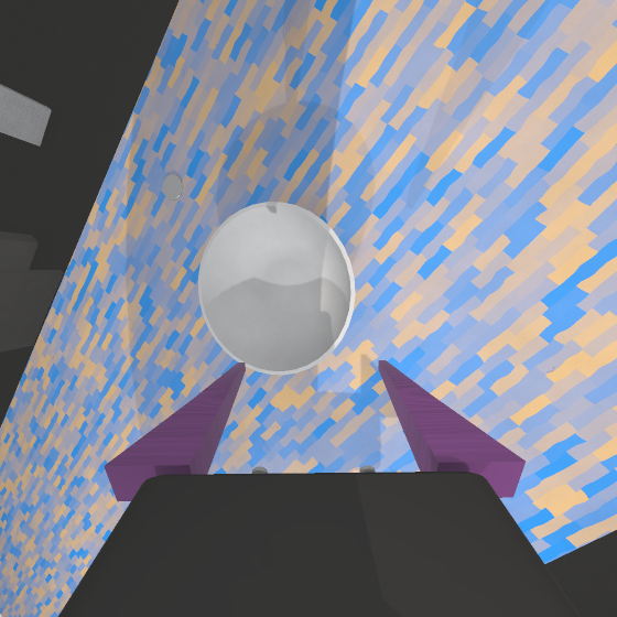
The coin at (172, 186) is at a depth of 26 centimeters.
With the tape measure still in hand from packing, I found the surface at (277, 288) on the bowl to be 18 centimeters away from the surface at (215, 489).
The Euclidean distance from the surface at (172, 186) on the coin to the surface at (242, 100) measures 11 centimeters.
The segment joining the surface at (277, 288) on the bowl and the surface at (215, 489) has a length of 18 centimeters.
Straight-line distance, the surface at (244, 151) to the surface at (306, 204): 8 centimeters.
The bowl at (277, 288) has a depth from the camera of 24 centimeters.
